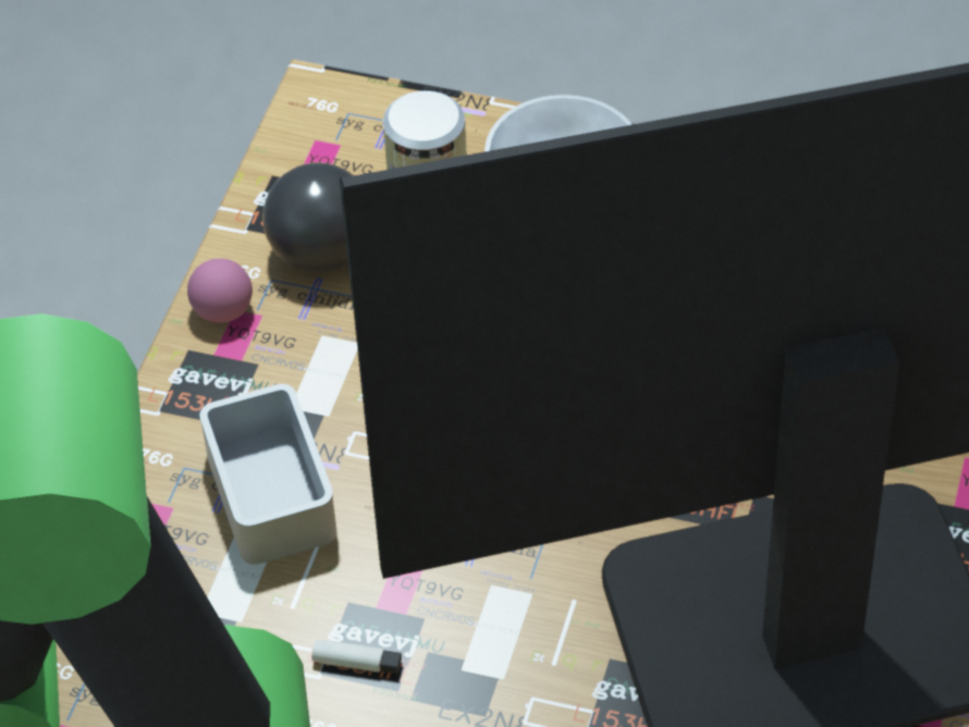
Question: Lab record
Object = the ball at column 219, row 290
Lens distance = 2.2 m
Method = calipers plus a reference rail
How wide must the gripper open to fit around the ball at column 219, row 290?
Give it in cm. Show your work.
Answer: Distance from the camera = 220.0 cm (given)
Opposite edges: (187, 290), (252, 290)
Size in pixels = 252 − 187 = 65 px
Focal length ≈ 2660 px
Real size = distance from the camera × size in pixels ÷ focal length = 220.0 × 65 ÷ 2660 = 5.4 cm
